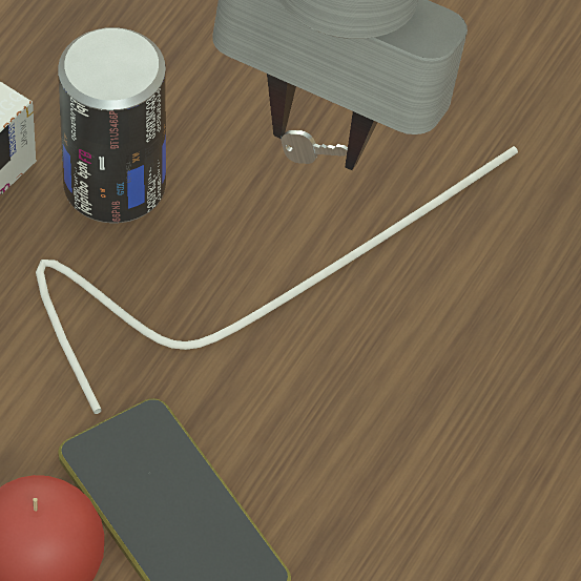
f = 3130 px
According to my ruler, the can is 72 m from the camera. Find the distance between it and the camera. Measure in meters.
72 m can't be right. It looks like about 1.91 m.
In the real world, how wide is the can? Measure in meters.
0.06 m
